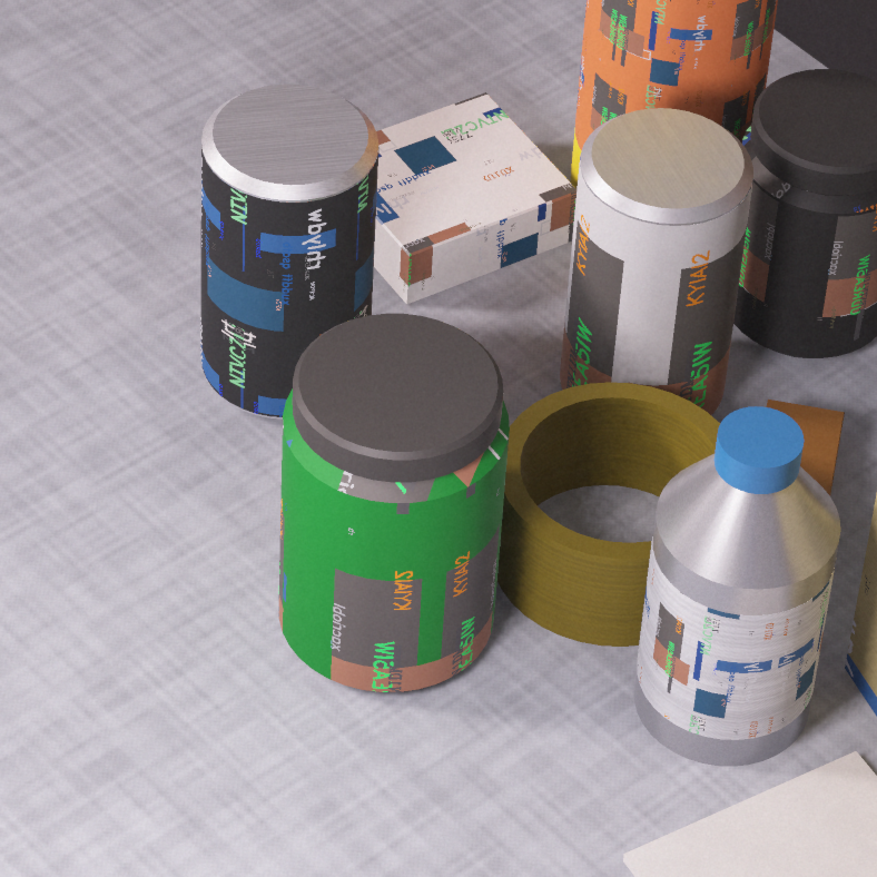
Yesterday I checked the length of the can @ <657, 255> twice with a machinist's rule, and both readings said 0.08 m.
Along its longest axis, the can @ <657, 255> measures 0.08 m.
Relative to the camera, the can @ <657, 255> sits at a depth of 1.06 m.
